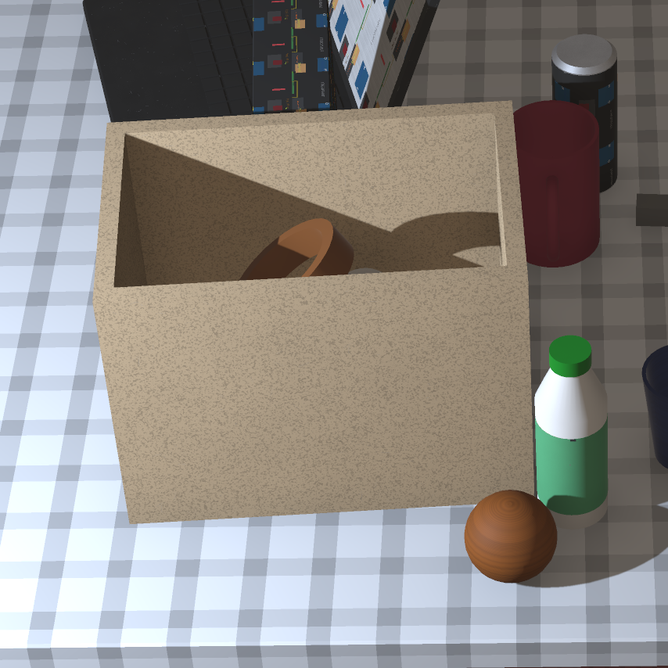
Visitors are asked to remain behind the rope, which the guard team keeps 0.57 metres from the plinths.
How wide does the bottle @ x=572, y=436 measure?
About 0.05 metres
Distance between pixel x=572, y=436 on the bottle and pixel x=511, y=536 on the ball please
About 0.08 metres
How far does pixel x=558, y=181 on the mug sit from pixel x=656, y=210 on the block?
About 0.12 metres
